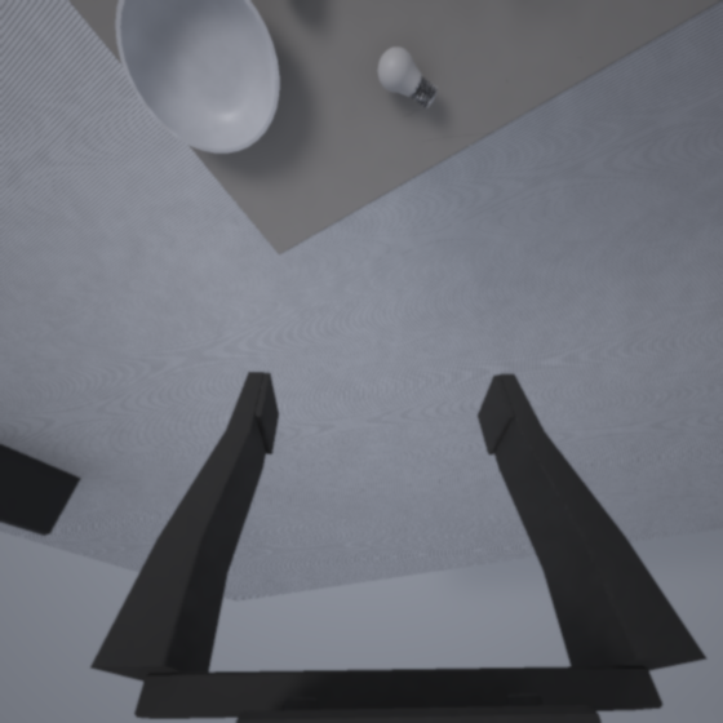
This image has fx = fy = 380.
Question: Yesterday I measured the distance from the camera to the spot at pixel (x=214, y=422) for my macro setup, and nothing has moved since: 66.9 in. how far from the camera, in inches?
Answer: 66.9 in.

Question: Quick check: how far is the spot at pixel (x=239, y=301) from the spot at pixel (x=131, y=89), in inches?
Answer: 22.3 in.

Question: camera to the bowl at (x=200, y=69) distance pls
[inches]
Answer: 9.4 in.

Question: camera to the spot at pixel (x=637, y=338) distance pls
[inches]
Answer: 51.6 in.

